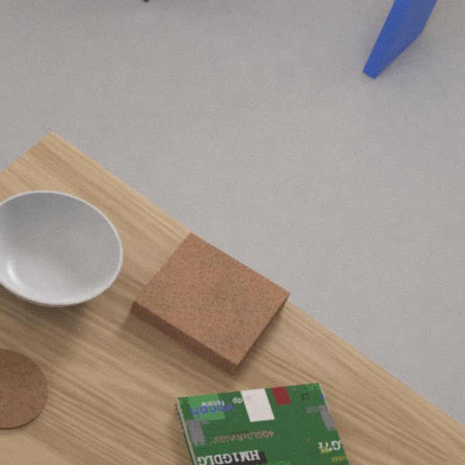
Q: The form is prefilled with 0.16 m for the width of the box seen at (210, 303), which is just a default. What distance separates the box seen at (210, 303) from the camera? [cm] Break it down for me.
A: Real size ≈ 13.3 cm
Edge pixels: (158, 270), (261, 335)
Apparent size = sqrt((261 - 158)^2 + (335 - 270)^2) = 122 px
Focal length ≈ 1460 px
Distance = focal length * real size / apparent size = 1460 * 13.3 / 122 = 159.2 cm
